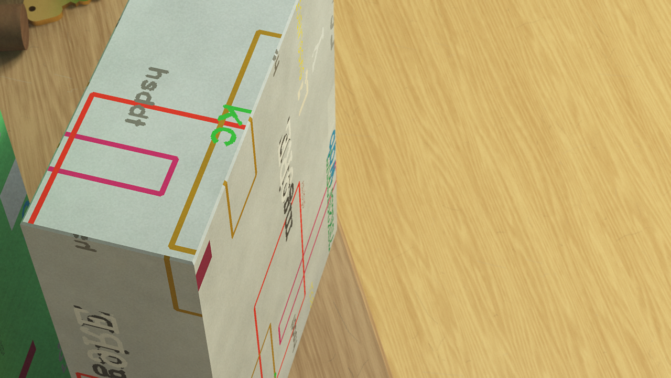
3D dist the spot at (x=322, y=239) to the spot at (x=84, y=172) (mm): 221
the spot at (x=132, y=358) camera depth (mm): 524
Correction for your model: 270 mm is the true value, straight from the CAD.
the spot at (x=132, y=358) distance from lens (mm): 270
